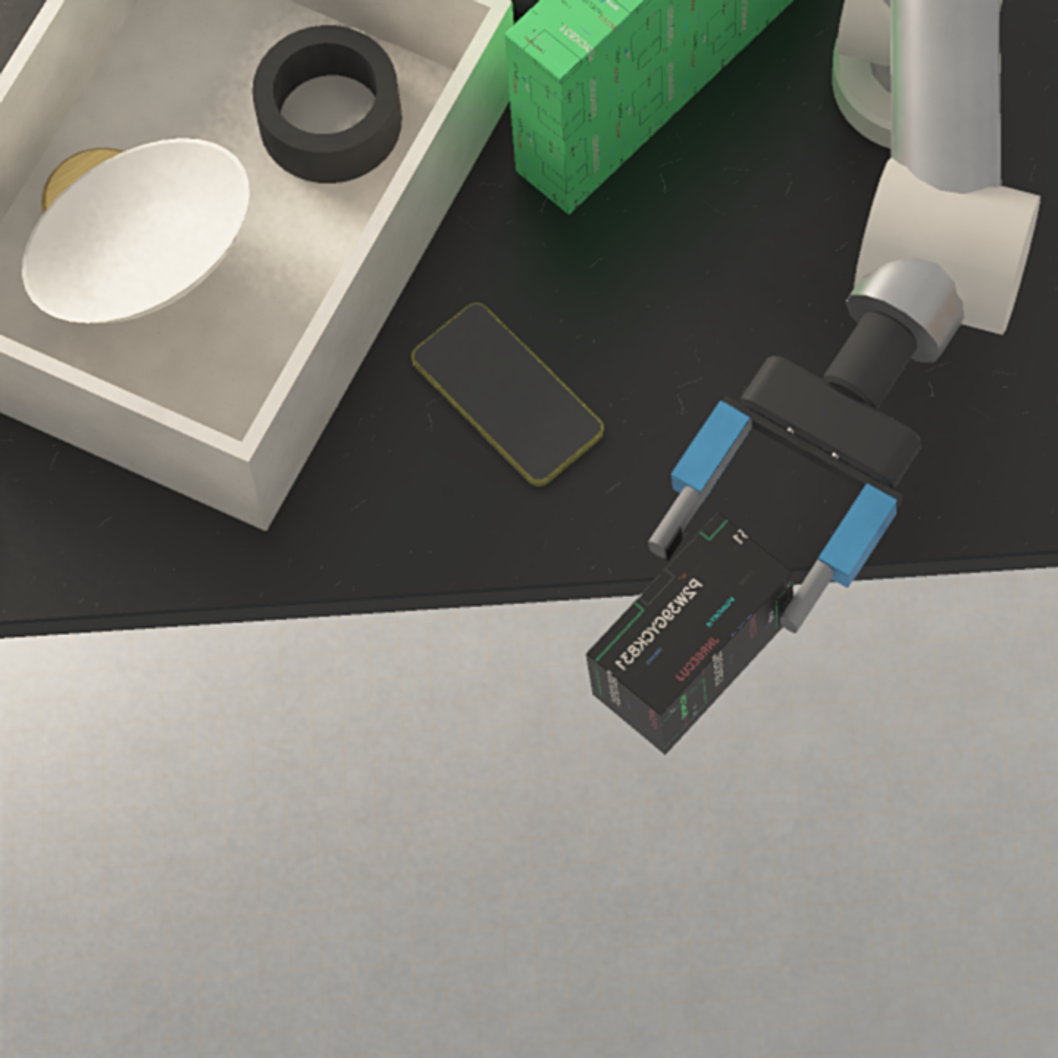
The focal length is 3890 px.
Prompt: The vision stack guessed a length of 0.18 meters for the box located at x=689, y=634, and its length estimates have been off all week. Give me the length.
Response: 0.14 meters

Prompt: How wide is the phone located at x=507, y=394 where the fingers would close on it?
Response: 0.07 meters

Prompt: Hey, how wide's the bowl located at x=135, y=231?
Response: 0.17 meters

